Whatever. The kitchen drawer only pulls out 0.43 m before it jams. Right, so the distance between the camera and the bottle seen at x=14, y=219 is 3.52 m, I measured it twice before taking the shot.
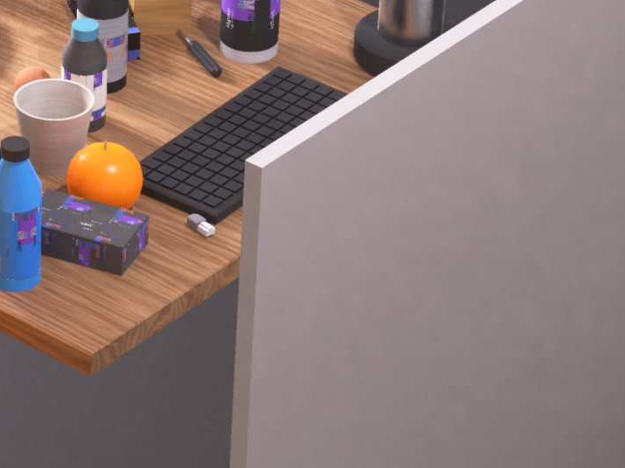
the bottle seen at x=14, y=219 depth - 3.52 m
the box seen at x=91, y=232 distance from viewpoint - 3.6 m
